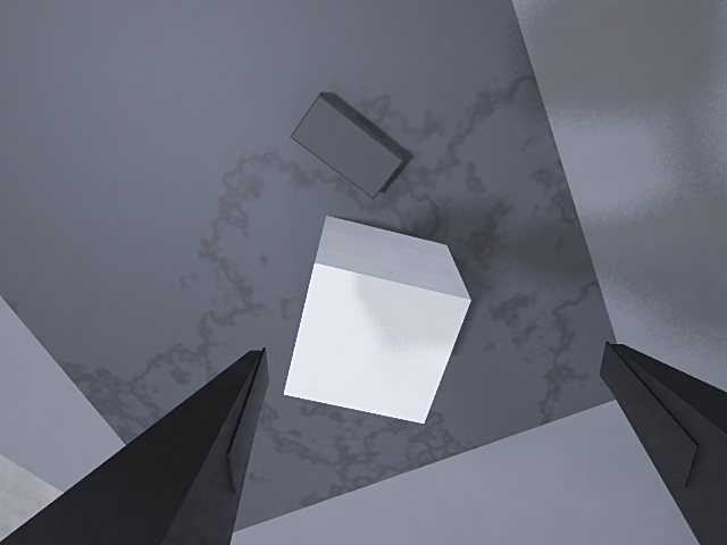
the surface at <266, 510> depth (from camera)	284 millimeters
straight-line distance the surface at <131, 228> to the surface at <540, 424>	222 millimeters
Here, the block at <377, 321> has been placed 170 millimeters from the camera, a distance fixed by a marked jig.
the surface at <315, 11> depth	181 millimeters
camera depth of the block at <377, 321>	170 millimeters
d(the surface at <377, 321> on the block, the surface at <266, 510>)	171 millimeters
